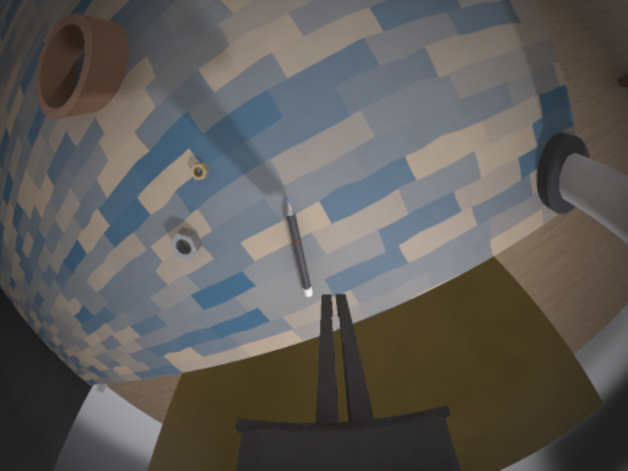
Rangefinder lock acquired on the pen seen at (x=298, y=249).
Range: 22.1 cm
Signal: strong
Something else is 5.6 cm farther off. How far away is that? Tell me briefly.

That comes to 27.7 cm.

